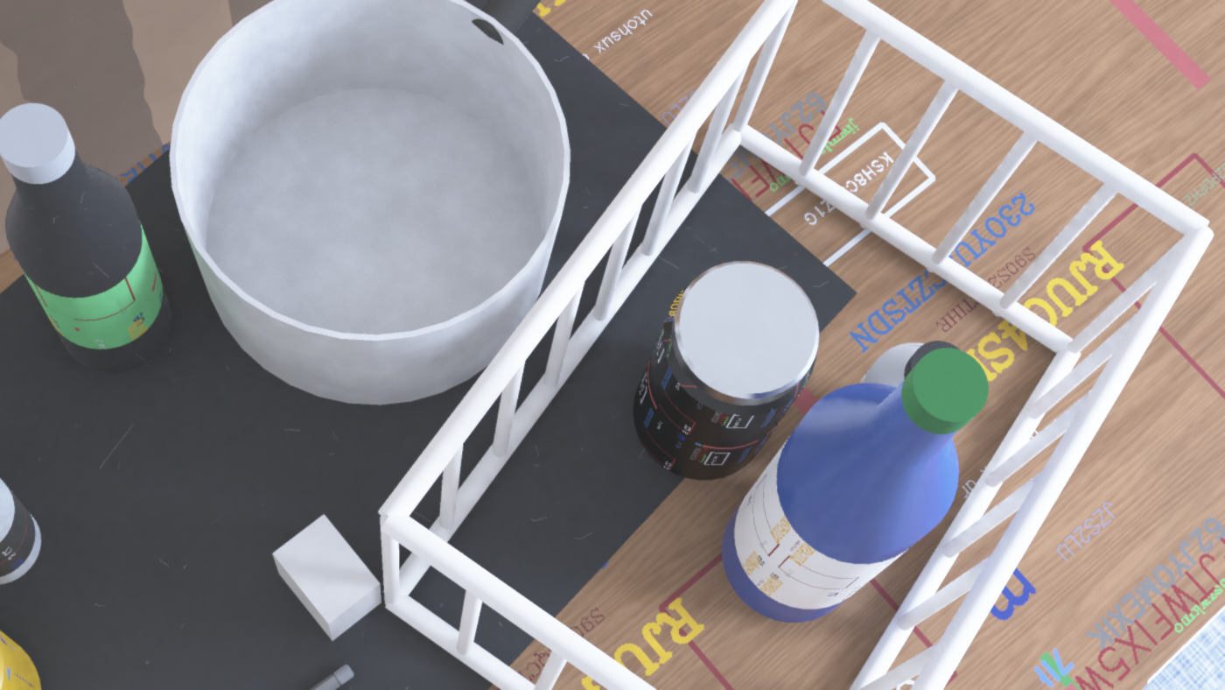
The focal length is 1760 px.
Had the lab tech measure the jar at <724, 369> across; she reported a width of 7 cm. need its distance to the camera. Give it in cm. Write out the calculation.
Real size = 7.0 cm (as stated)
Edges: (658, 337), (791, 404)
Size in pixels = √((791 − 658)² + (404 − 337)²) = 149 px
Distance = focal length × real size ÷ size in pixels = 1760 × 7.0 ÷ 149 = 82.7 cm
